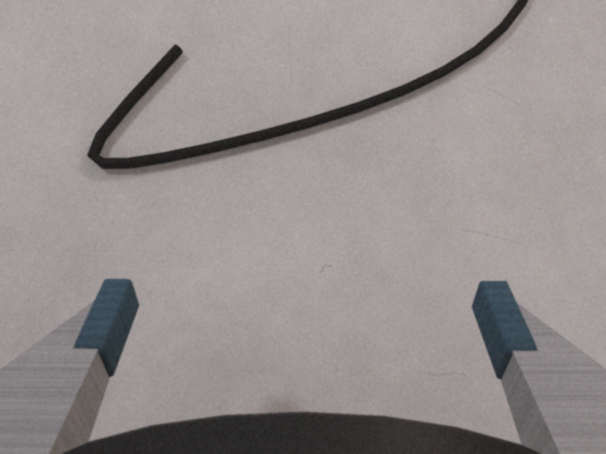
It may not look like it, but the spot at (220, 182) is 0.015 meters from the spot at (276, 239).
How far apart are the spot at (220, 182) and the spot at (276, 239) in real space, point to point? 0.015 meters.
